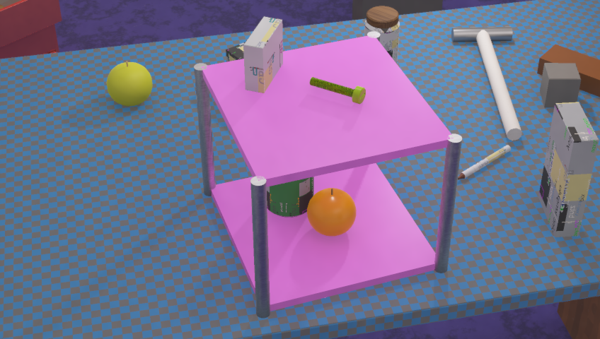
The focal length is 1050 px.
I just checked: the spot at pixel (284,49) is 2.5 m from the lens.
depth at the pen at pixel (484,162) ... 2.13 m
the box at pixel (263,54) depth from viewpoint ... 1.78 m
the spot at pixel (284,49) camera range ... 2.5 m
